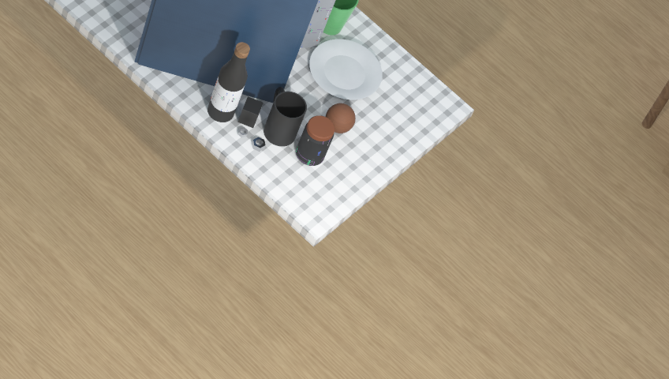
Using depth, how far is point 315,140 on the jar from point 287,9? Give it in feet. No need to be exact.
1
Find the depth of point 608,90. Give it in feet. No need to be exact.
19
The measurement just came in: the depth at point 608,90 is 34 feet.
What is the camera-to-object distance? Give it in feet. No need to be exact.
34
